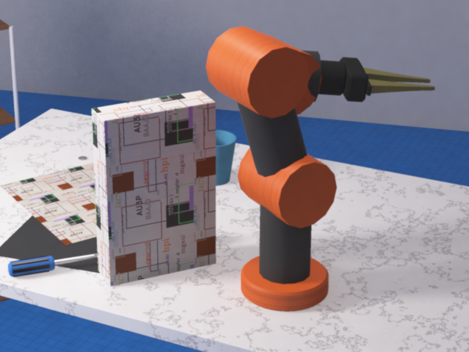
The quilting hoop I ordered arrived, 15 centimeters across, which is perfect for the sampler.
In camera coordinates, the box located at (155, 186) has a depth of 206 centimeters.
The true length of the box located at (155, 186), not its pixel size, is 30 centimeters.
